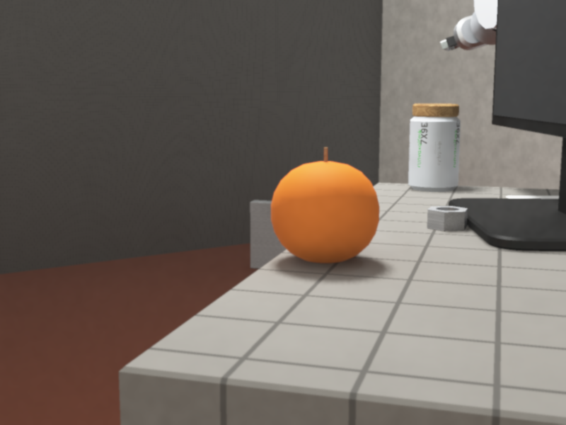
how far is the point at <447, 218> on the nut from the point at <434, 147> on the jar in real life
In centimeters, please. 26
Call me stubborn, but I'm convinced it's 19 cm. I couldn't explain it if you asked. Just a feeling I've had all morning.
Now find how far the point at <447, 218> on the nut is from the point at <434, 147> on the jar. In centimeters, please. 26
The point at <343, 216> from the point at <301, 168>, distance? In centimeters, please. 5
